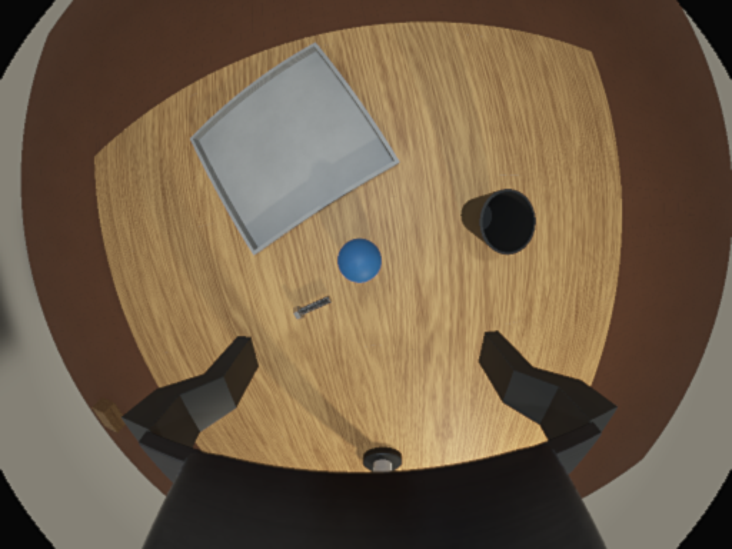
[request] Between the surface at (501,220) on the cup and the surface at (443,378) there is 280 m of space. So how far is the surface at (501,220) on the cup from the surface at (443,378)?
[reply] That 280 m doesn't fit this picture. I'd estimate 275 millimetres.
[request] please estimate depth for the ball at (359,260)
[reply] 299 millimetres
